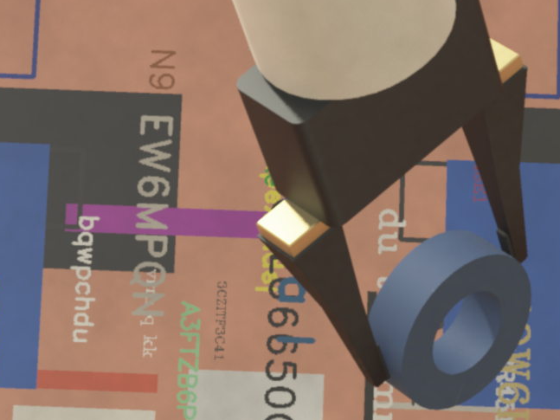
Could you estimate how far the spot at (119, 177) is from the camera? 1.773 meters
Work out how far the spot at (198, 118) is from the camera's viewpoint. 1.782 meters
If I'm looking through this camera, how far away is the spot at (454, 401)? 0.887 meters
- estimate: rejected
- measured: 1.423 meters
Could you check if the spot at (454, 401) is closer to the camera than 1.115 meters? No
